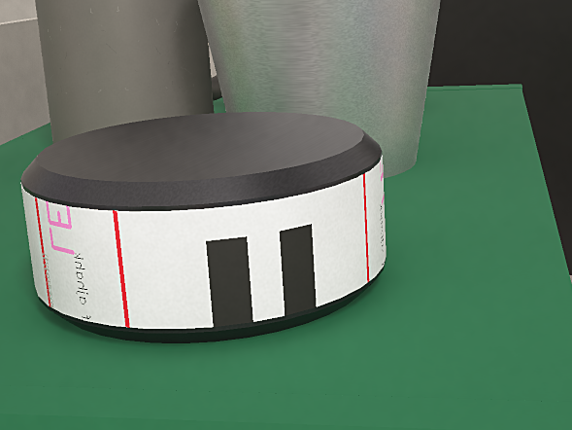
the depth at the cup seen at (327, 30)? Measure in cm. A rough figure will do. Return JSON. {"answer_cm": 30}
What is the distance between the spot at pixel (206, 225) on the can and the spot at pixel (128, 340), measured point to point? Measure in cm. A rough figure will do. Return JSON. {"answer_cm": 3}
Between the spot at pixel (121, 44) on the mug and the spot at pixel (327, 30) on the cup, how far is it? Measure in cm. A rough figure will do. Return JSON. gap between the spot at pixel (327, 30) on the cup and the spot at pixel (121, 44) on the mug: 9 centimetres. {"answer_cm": 9}
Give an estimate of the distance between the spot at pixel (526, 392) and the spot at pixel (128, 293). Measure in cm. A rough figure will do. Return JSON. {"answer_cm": 8}
